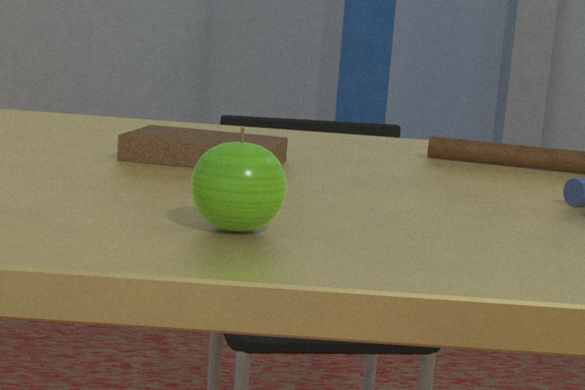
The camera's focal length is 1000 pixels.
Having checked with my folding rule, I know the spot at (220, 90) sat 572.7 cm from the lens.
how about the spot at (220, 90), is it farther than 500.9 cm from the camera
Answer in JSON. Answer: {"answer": true}
